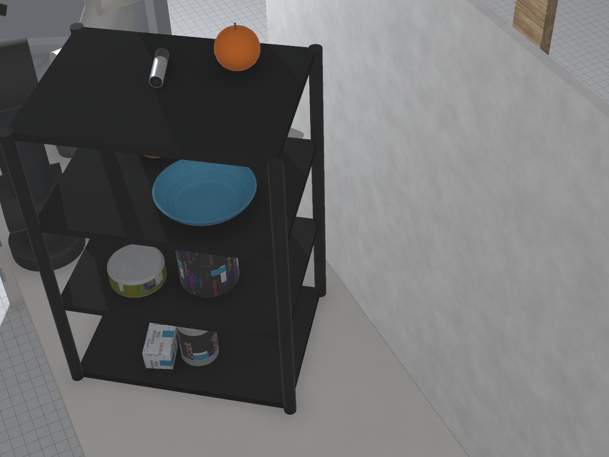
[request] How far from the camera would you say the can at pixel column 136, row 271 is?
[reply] 1.43 metres
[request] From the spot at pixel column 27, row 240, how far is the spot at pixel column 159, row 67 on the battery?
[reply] 0.58 metres
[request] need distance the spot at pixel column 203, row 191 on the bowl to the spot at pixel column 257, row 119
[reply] 0.18 metres
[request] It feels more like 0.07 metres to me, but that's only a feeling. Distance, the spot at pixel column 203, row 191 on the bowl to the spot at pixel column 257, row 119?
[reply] 0.18 metres
